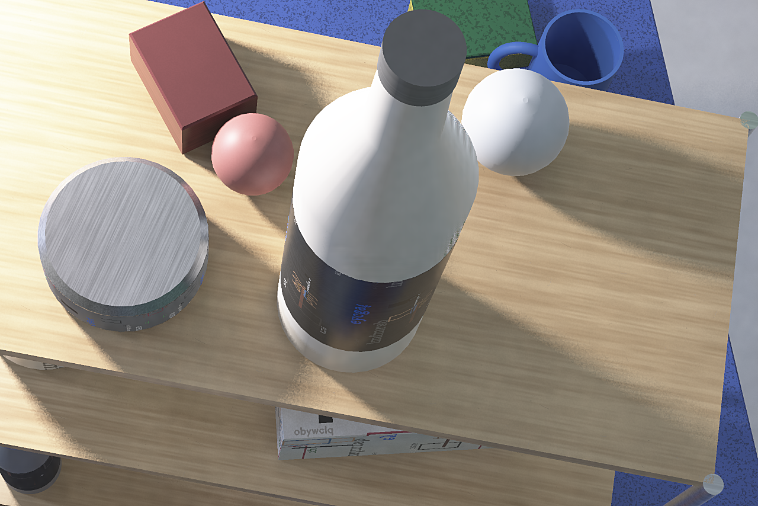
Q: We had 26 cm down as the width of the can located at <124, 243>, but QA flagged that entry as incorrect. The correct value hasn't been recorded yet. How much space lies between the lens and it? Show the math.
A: Actual size ≈ 8.4 cm
Edge pixels: (38, 244), (208, 244)
Apparent size = 208 − 38 = 170 px
Focal length ≈ 1660 px
Distance = focal length × actual size ÷ apparent size = 1660 × 8.4 ÷ 170 = 82.0 cm
